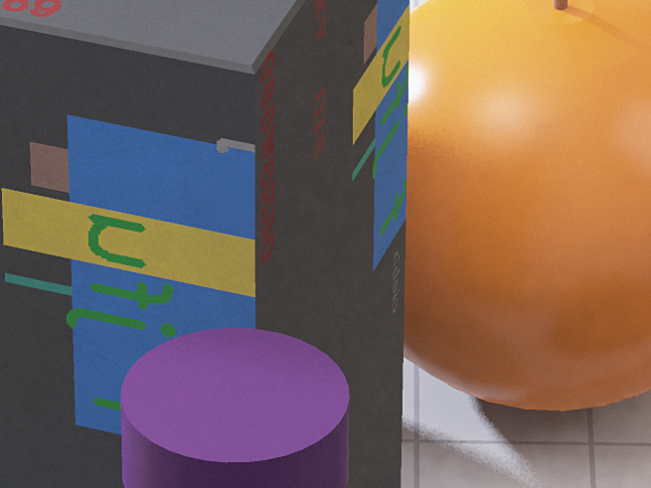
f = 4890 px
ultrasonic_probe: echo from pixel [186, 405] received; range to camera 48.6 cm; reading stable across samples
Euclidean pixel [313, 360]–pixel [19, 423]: 5.7 cm
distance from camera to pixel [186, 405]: 48.6 cm
